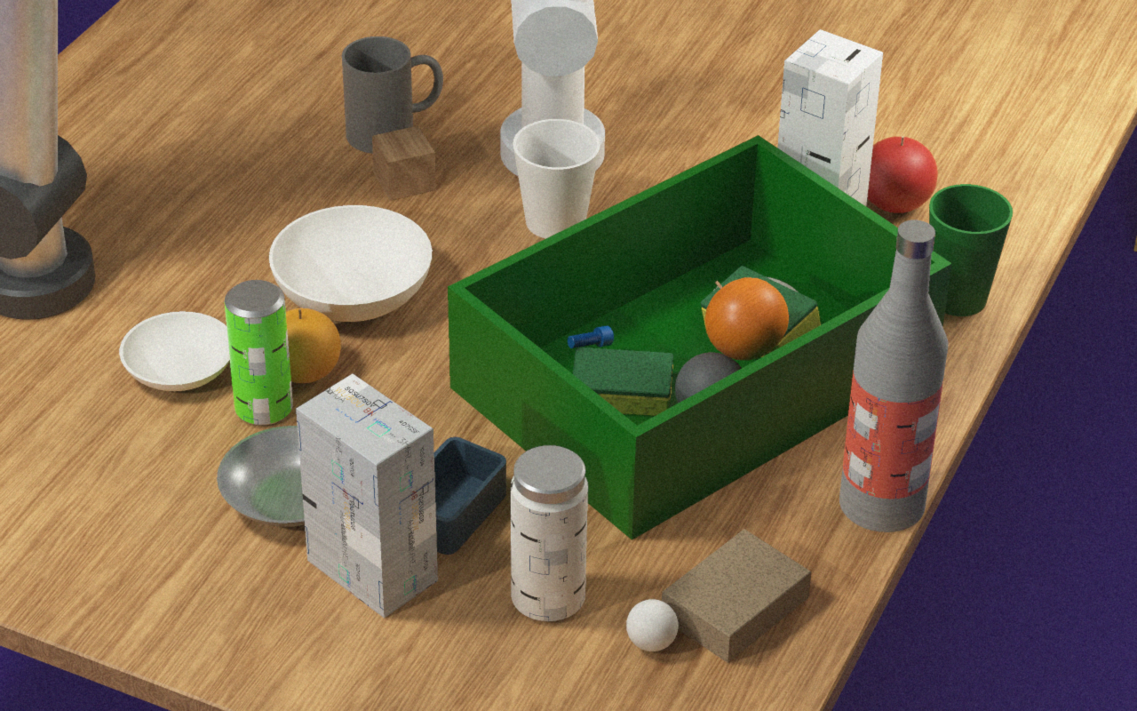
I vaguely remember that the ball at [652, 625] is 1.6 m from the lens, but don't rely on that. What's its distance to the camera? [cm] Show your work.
Physical size: about 4.2 cm
Opposite edges: (626, 625), (677, 625)
Size in pixels = 677 - 626 = 51 px
Focal length: about 2530 px
Depth = focal length * physical size / size in pixels = 2530 * 4.2 / 51 = 208.4 cm
